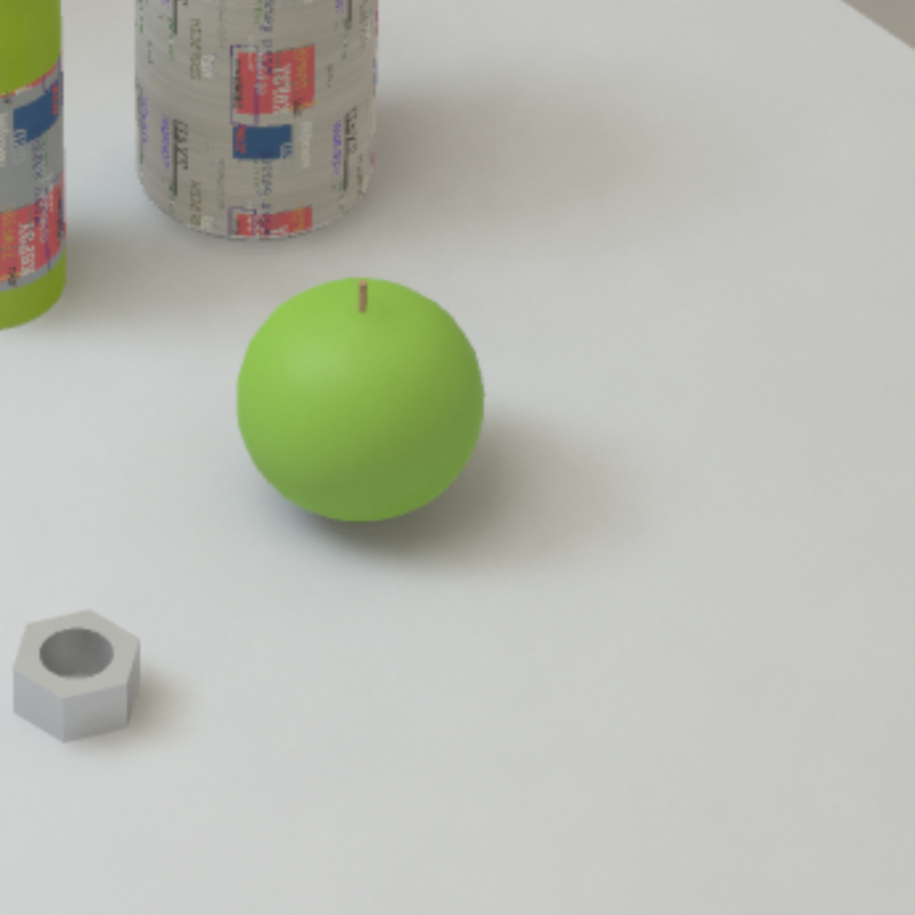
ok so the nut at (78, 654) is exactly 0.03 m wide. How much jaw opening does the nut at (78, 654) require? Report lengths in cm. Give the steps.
Actual size ≈ 3.0 cm (your figure)
There's nothing to calculate: the width is 3.0 cm.
